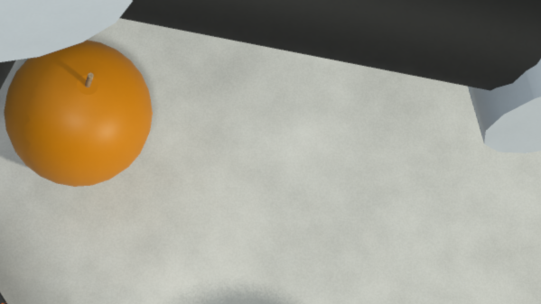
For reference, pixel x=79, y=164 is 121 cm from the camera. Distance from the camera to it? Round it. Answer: 121 cm
